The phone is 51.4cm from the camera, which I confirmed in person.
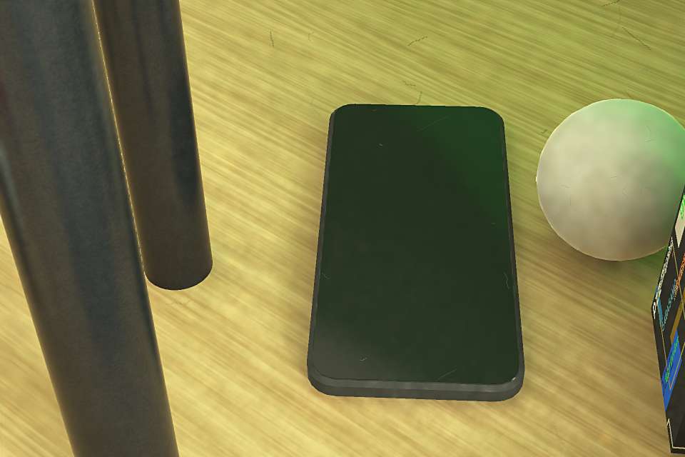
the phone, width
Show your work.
Depth = 51.4 cm (from the question)
Endpoints: (318, 248), (514, 255)
Apparent size = √((514 − 318)² + (255 − 248)²) = 196 px
Focal length ≈ 1120 px
Physical size = depth × apparent size / focal length = 51.4 × 196 / 1120 = 9.0 cm
